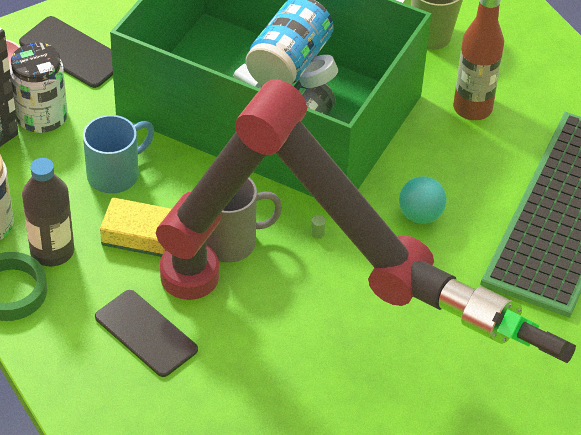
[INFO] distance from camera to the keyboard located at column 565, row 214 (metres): 2.42
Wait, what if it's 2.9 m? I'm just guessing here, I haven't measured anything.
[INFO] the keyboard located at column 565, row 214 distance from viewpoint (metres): 2.42
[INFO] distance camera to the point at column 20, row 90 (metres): 2.45
